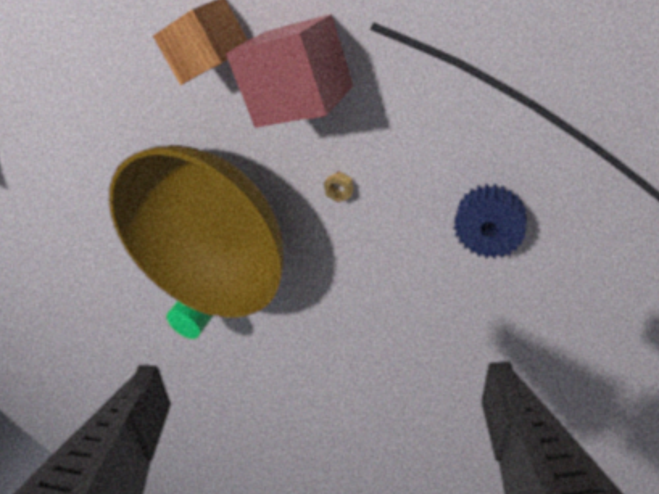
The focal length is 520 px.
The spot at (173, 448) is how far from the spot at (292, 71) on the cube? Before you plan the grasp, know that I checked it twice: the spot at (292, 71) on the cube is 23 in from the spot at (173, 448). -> 23 in
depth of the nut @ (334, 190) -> Approximately 11.3 in
